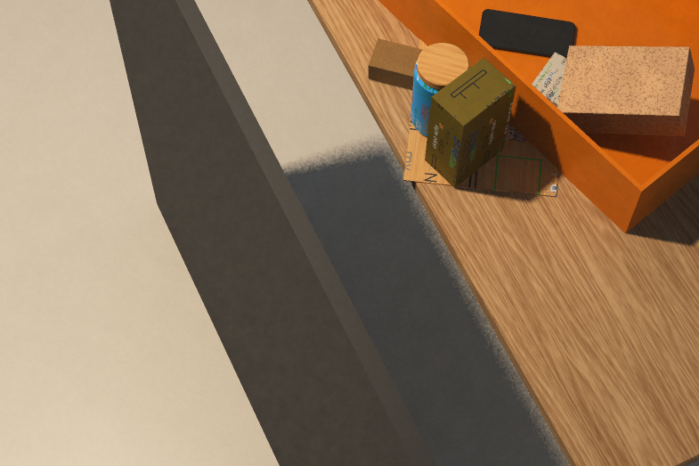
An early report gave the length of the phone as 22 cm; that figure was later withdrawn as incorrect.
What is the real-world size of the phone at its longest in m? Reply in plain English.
Probably 0.15 metres.
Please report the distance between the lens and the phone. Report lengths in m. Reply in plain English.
Its depth is about 2.12 metres.
